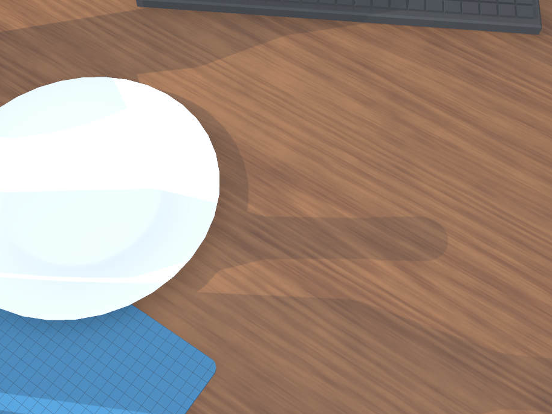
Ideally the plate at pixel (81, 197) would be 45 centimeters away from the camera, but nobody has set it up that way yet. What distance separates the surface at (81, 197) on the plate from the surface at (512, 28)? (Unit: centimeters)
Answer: 47.6
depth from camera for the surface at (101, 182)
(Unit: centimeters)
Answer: 65
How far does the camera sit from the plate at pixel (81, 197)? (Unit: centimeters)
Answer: 64.2
